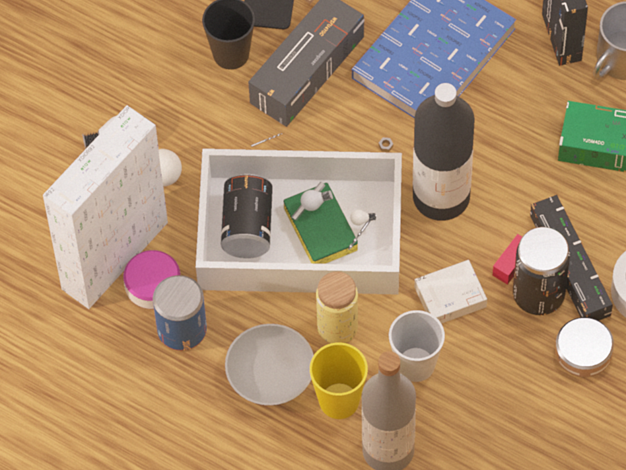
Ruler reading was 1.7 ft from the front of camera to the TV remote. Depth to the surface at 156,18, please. 16 ft
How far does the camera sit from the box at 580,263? 15.1 ft
